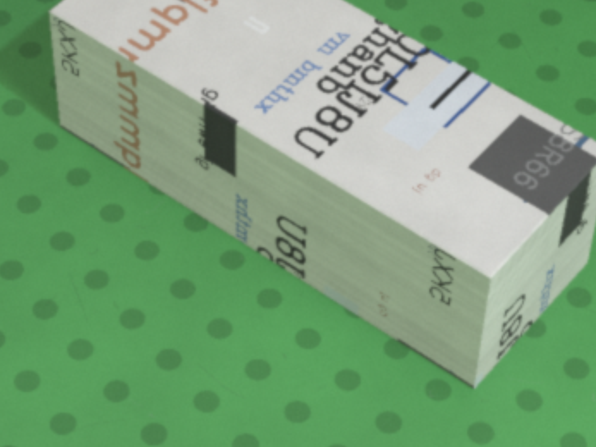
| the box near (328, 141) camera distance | 765 mm |
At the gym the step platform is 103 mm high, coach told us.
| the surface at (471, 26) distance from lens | 903 mm |
